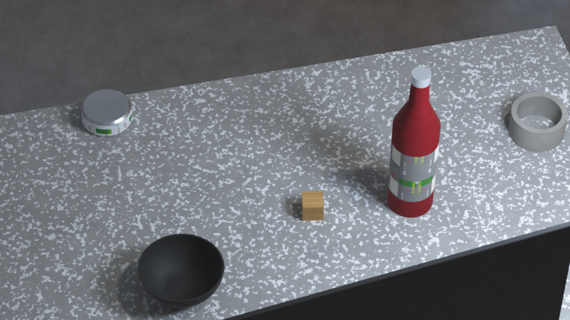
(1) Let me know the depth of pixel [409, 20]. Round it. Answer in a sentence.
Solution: Relative to the camera, pixel [409, 20] sits at a depth of 4.6 m.
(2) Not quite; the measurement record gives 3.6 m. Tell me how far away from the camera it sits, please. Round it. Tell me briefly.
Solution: The camera is separated from pixel [409, 20] by 3.6 m.
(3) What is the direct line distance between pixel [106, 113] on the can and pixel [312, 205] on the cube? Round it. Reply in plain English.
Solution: Straight-line distance, pixel [106, 113] on the can to pixel [312, 205] on the cube: 0.3 m.
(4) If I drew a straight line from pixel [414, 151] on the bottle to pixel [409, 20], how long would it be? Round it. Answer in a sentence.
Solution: The Euclidean distance from pixel [414, 151] on the bottle to pixel [409, 20] measures 1.2 m.
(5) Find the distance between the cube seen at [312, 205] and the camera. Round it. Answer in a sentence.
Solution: The cube seen at [312, 205] has a depth from the camera of 2.5 m.
